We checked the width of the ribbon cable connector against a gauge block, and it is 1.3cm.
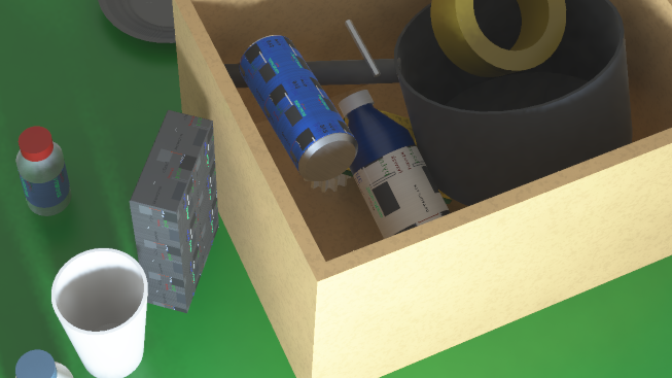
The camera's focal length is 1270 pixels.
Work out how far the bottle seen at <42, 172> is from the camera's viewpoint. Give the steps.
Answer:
Real span: about 4.2 cm
Endpoints: (19, 176), (65, 165)
Span in pixels = sqrt((65 - 19)^2 + (176 - 165)^2) = 47 px
Distance from the camera = focal length * real span / span in pixels = 1270 * 4.2 / 47 = 113.5 cm
